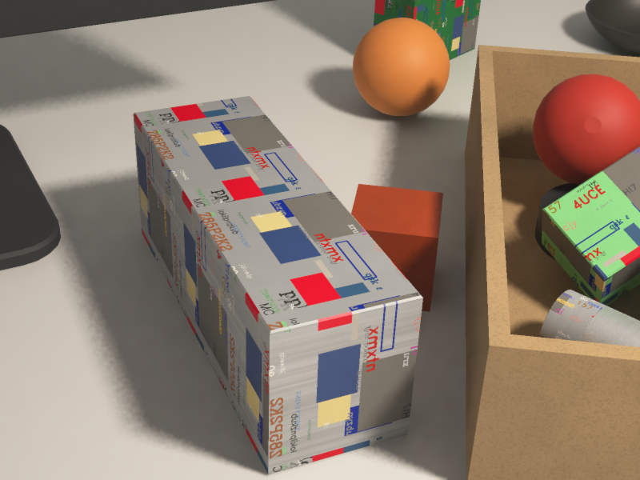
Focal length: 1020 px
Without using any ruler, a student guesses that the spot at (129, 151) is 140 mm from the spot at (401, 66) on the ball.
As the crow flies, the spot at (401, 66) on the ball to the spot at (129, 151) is 185 mm.
